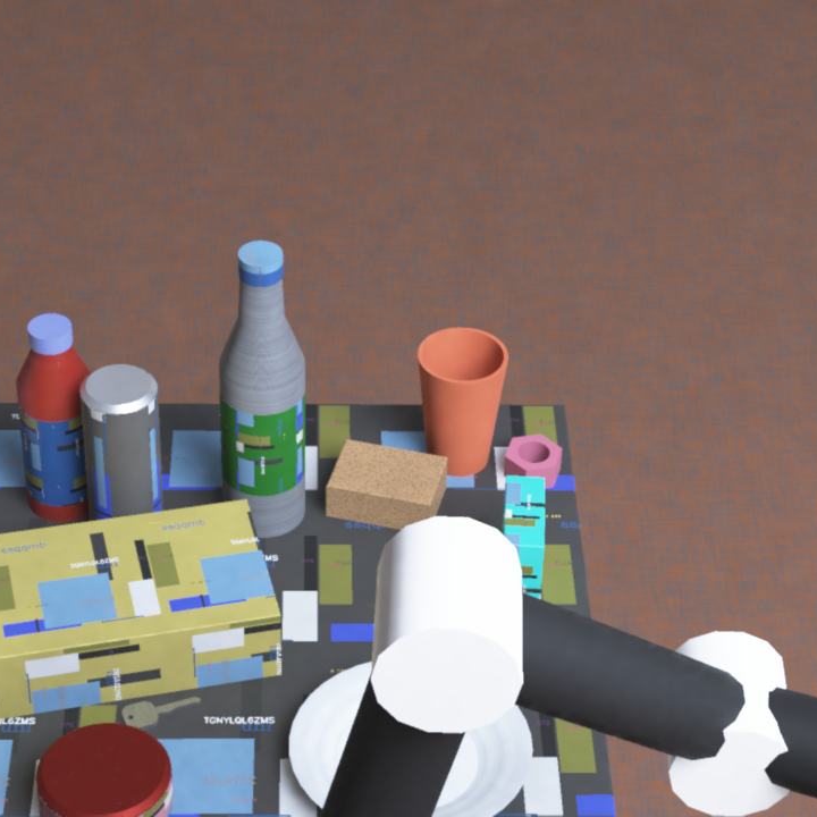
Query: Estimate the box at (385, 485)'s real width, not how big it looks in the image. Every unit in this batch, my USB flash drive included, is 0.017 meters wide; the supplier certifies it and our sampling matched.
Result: about 0.08 meters
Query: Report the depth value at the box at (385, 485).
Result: about 1.74 meters
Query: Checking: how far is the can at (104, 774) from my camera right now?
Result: about 1.5 meters
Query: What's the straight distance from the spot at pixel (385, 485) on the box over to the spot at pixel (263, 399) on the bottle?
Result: about 0.13 meters
